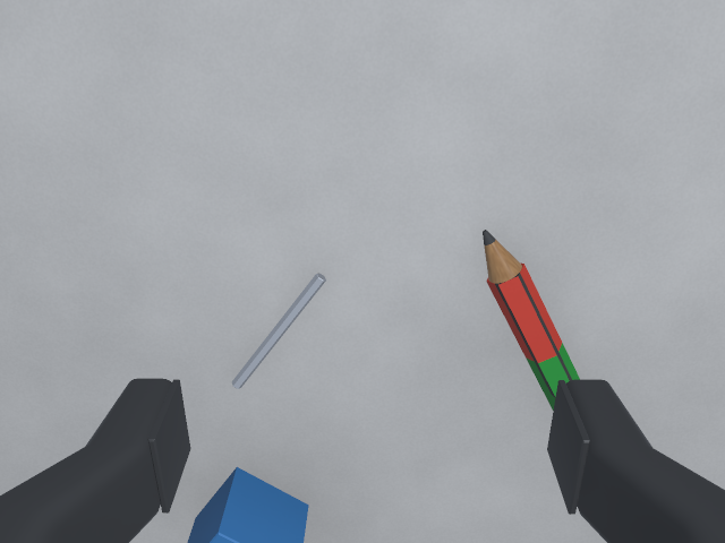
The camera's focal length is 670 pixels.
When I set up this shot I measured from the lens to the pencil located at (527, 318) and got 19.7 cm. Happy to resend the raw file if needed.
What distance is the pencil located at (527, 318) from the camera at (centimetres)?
19.7 centimeters
